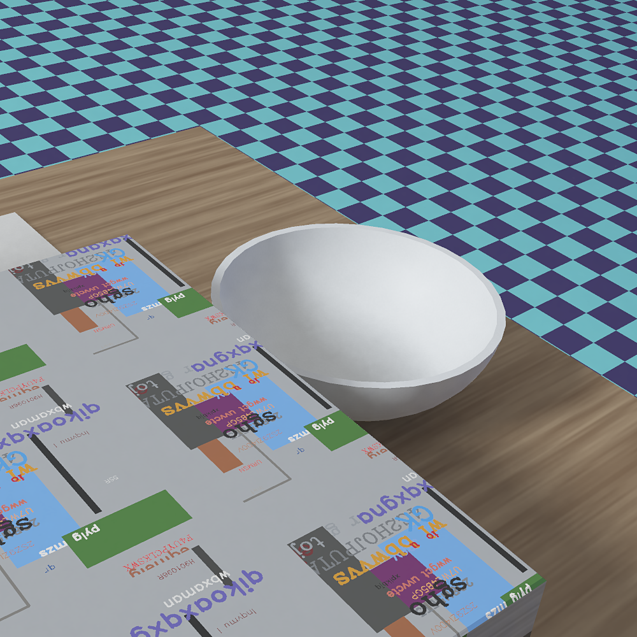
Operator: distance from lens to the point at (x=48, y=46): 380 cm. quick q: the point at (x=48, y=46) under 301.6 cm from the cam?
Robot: nope
